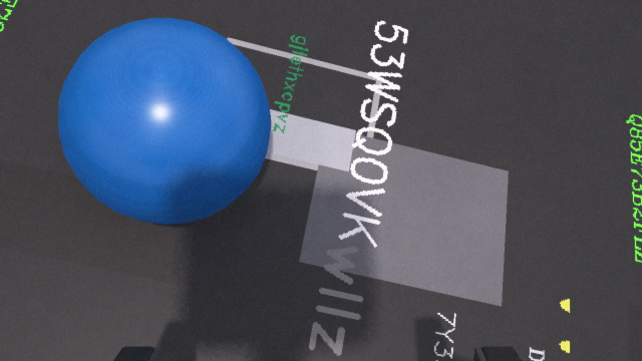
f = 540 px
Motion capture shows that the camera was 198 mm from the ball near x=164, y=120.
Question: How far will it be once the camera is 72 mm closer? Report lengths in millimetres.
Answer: 126 mm

